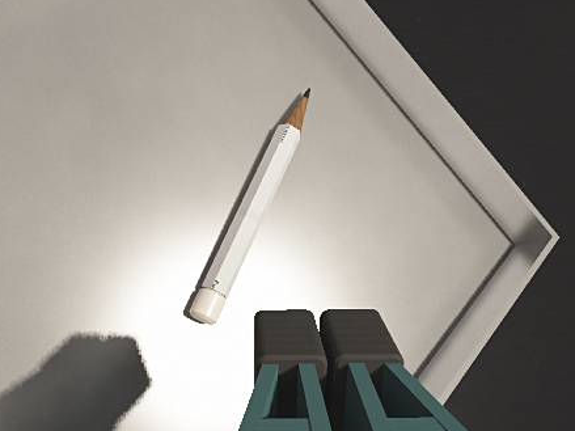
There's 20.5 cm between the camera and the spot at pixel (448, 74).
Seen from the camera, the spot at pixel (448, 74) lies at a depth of 20.5 cm.
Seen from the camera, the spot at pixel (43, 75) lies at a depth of 13.8 cm.
